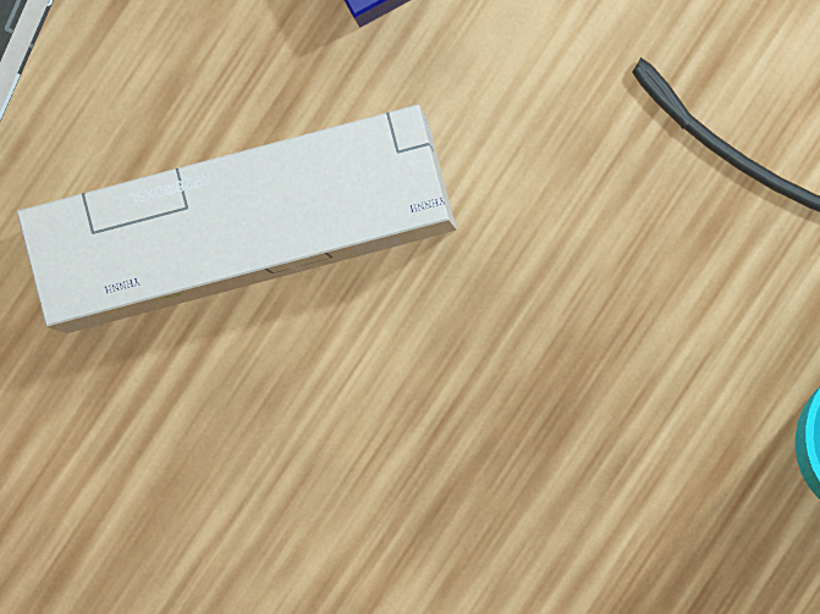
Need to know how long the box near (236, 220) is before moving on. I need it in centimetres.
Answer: 17.4 cm
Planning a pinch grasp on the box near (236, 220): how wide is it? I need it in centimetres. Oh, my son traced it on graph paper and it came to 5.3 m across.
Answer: I think there's been a mix-up: it looks like 5.3 cm, not 5.3 m.
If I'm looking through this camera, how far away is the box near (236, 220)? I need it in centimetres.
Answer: 101.3 cm
